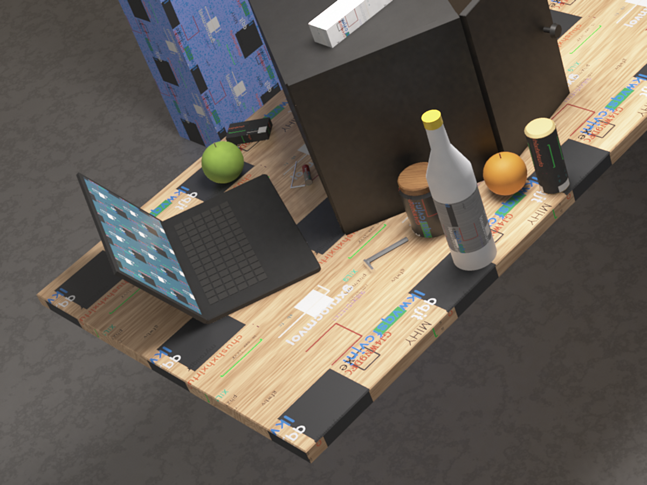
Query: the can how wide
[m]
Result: roughly 0.05 m
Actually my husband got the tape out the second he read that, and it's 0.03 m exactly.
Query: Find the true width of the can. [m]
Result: 0.03 m
